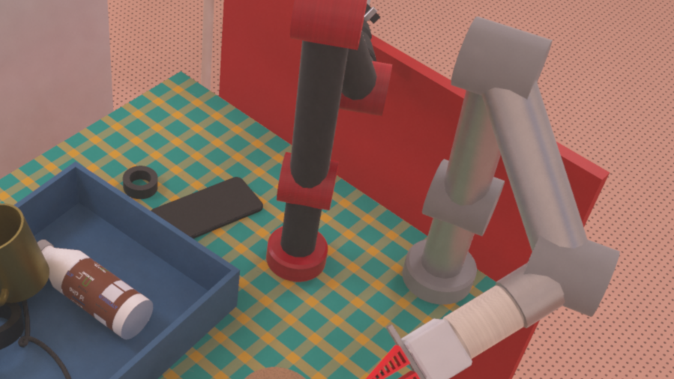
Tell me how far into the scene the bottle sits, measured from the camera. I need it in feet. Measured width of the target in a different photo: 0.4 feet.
4.2 feet

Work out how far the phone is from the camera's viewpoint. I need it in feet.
4.8 feet

